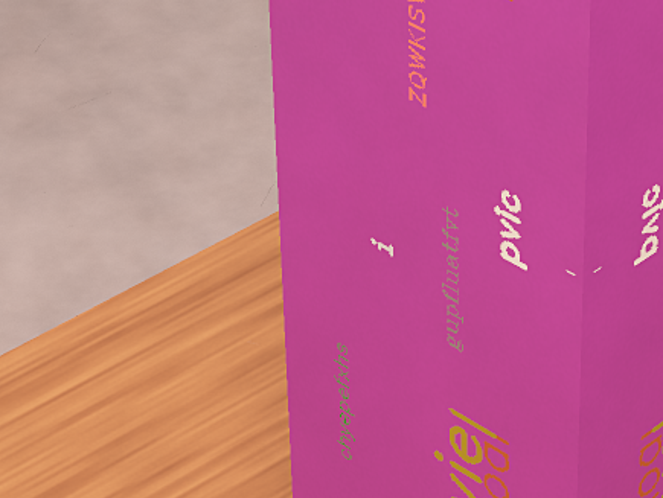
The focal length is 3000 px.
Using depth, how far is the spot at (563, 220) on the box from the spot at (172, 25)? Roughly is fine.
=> Approx. 80 inches
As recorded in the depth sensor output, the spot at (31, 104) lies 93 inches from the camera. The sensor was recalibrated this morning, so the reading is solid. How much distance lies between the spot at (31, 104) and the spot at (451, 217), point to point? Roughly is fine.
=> Approx. 76 inches
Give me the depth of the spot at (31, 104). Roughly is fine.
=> 93 inches
